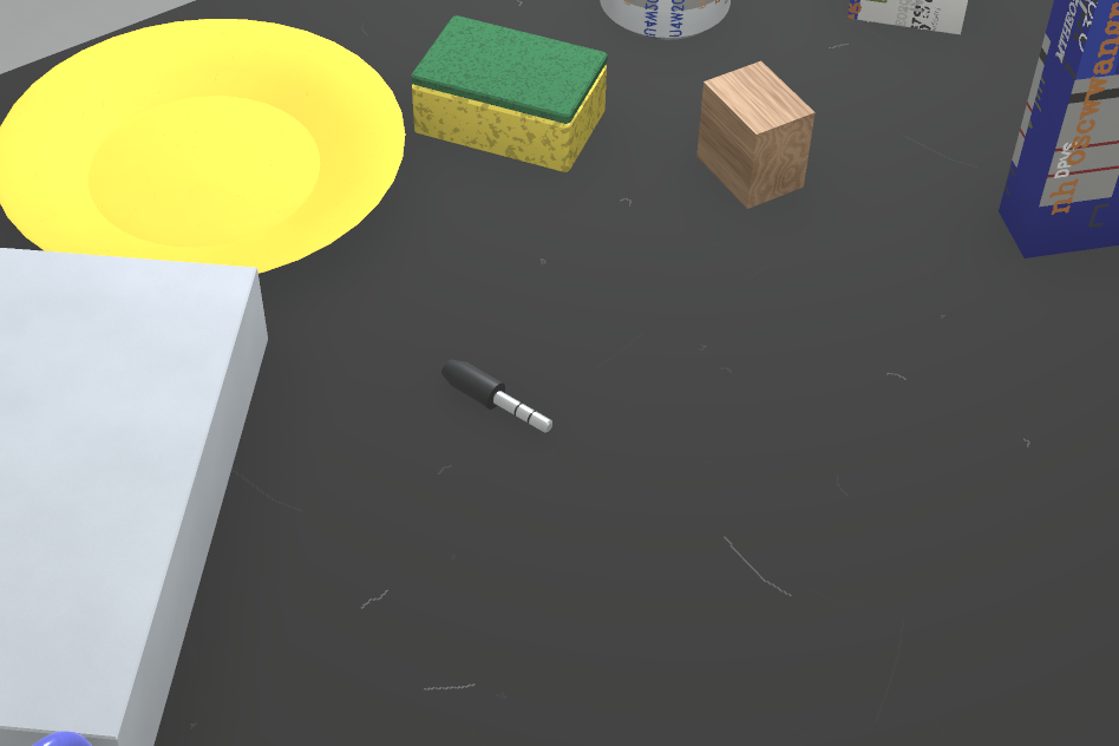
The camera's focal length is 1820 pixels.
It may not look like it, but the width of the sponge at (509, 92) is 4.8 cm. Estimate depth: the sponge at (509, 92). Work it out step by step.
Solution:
True size = 4.8 cm (as stated)
Opposite edges: (492, 153), (522, 32)
Size in the image = √((522 - 492)² + (153 - 32)²) = 125 px
Depth = focal length · true size / size in the image = 1820 · 4.8 / 125 = 69.9 cm
